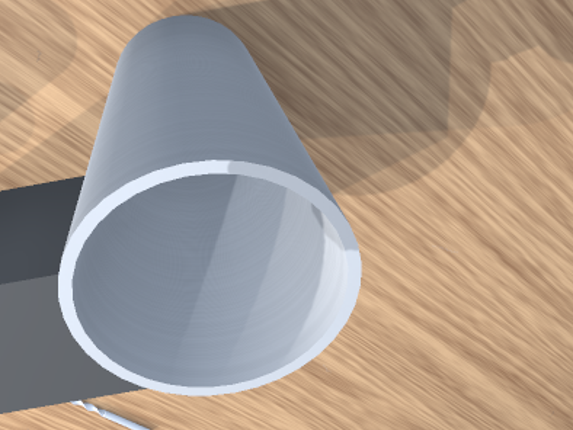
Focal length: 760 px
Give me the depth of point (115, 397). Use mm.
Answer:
331 millimeters
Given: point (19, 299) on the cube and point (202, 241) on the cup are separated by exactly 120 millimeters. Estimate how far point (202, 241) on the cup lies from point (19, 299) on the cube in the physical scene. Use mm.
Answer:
120 millimeters
